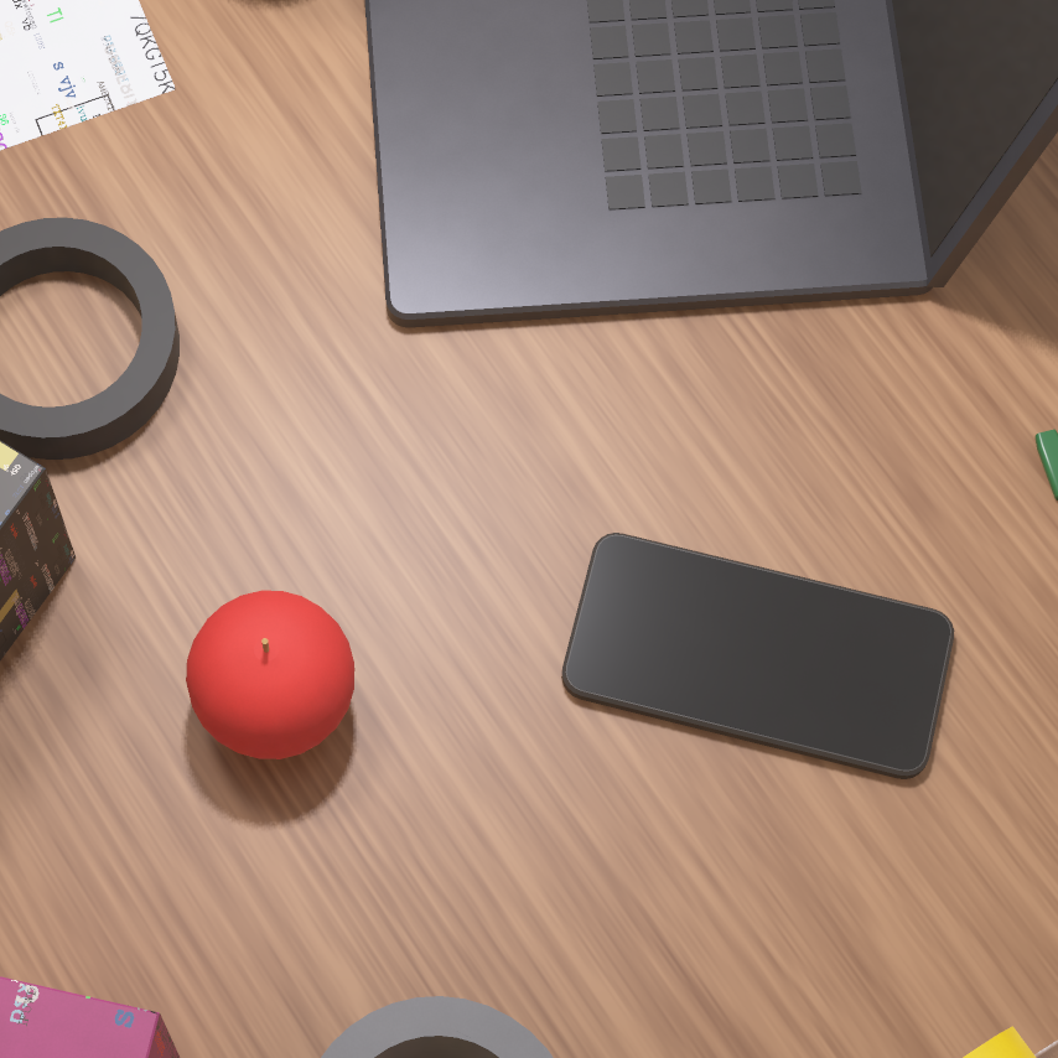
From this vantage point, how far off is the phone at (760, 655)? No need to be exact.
114 cm.
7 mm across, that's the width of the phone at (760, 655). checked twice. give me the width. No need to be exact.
7 mm can't be right. It looks like about 7 cm.
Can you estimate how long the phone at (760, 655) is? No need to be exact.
15 cm.
